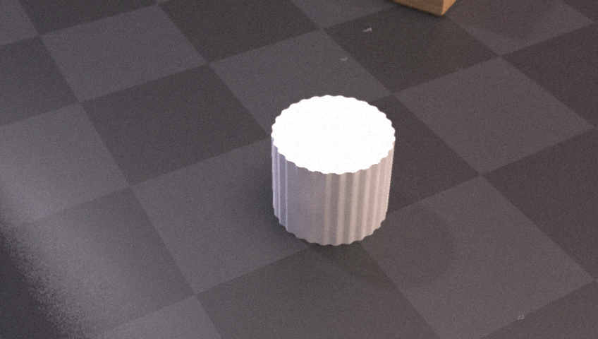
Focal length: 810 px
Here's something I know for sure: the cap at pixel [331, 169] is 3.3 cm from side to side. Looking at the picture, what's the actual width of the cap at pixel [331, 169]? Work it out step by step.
Physical span ~ 3.3 cm (your figure)
There's nothing to calculate: the width is 3.3 cm.
